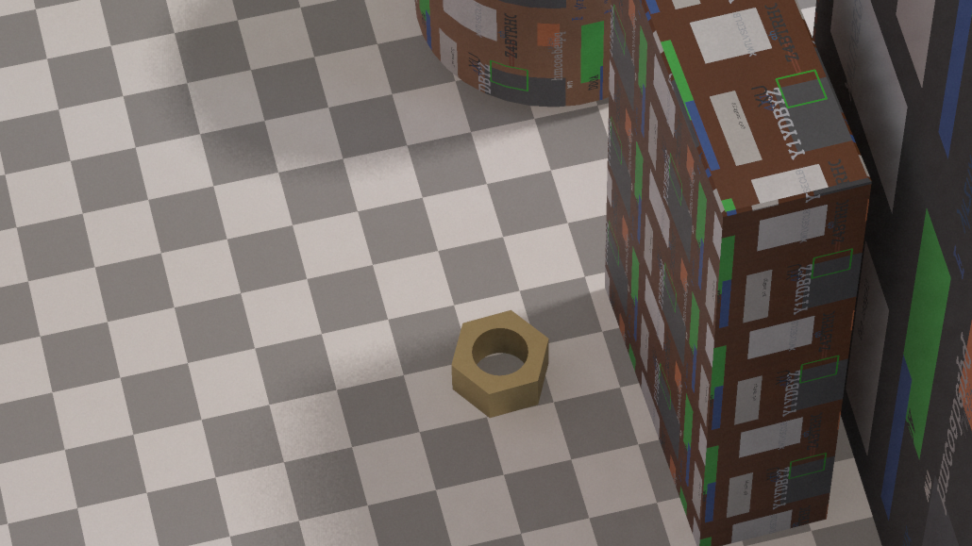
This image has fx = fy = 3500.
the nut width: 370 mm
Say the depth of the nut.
~1024 mm
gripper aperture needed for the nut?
I think there's been a mix-up: it looks like 27 mm, not 370 mm.
